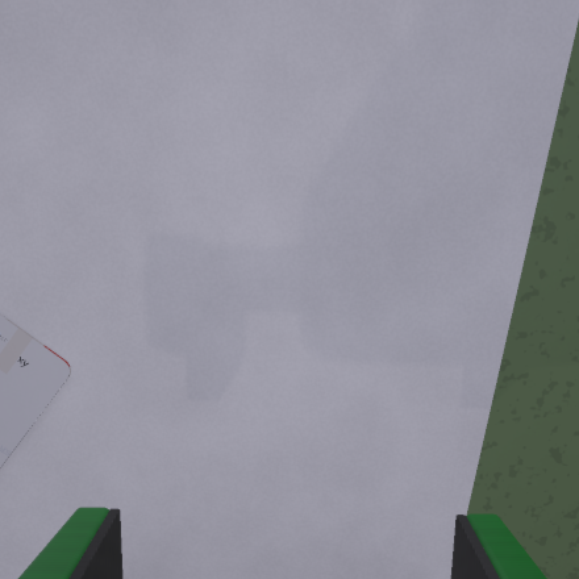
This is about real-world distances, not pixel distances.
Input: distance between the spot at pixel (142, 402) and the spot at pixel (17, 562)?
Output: 6.1 centimetres.
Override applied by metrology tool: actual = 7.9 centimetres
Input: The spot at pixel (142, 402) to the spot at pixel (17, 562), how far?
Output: 7.9 centimetres.
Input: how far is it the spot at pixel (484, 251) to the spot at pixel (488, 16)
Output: 6.8 centimetres.
